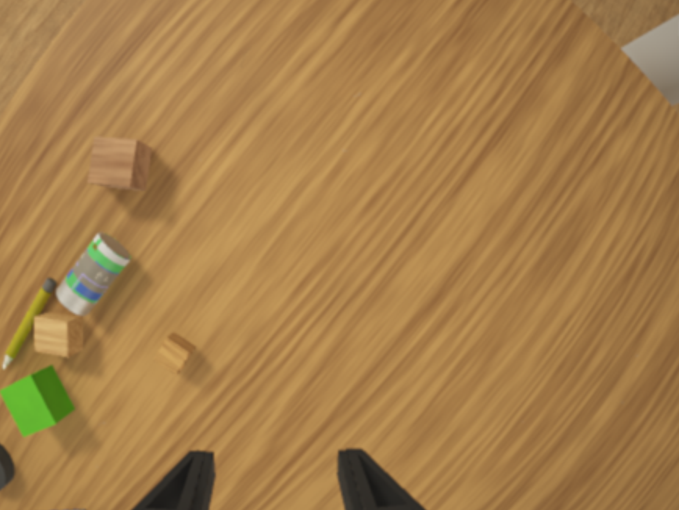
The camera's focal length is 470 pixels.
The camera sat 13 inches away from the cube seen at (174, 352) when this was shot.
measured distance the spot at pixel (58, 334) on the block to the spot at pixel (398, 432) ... 11 inches
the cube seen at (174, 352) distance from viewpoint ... 13 inches
